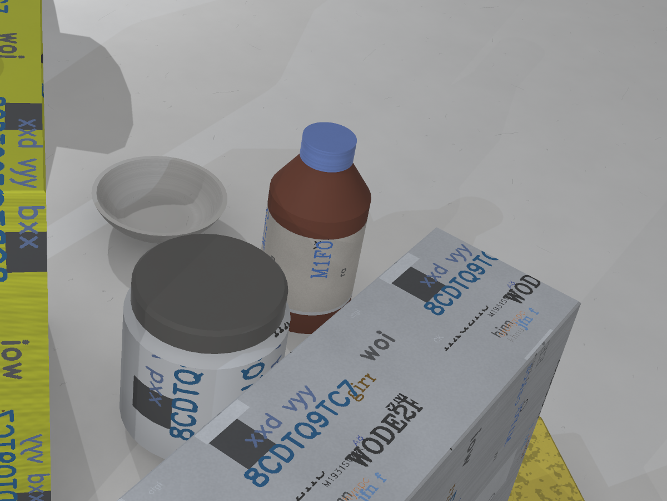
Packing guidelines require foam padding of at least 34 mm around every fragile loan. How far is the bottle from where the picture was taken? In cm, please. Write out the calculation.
Actual span ≈ 5.6 cm
Edge pixels: (265, 218), (363, 237)
Span in pixels = sqrt((363 - 265)^2 + (237 - 218)^2) = 100 px
Focal length ≈ 1130 px
Distance from the camera = focal length * actual span / span in pixels = 1130 * 5.6 / 100 = 63.3 cm
